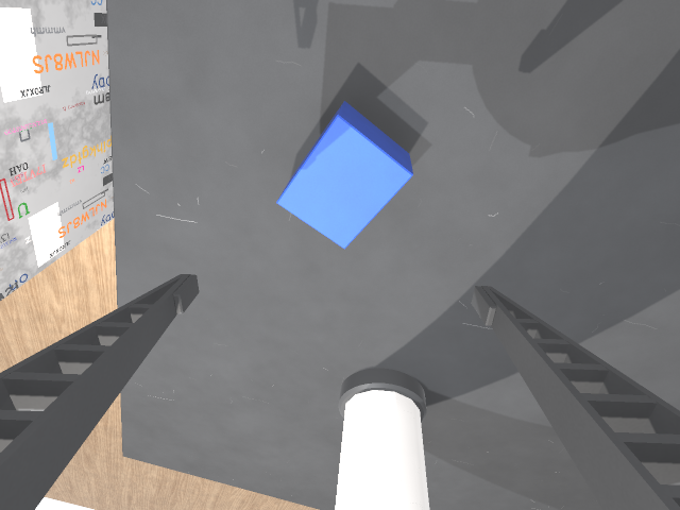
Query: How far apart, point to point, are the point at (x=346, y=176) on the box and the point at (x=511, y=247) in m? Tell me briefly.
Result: roughly 0.139m
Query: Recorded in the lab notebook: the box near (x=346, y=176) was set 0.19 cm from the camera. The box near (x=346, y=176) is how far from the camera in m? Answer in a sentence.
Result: It looks closer to 0.192m, so I'd double-check that 0.19 cm.
